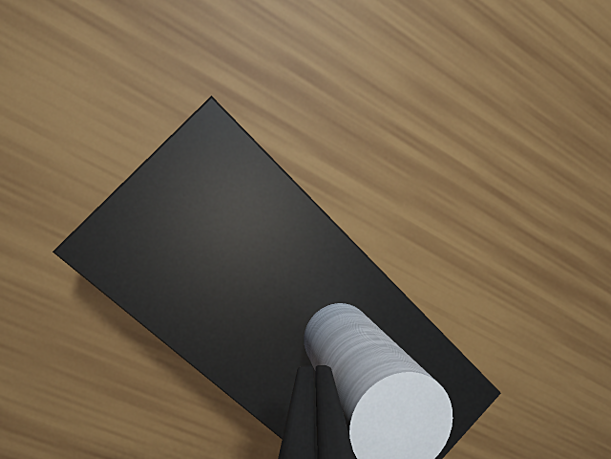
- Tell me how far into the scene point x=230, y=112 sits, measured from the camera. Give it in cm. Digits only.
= 16.8
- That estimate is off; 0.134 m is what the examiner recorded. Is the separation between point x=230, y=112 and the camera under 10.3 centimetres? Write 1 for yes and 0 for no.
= 0
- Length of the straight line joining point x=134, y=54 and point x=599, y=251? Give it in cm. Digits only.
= 20
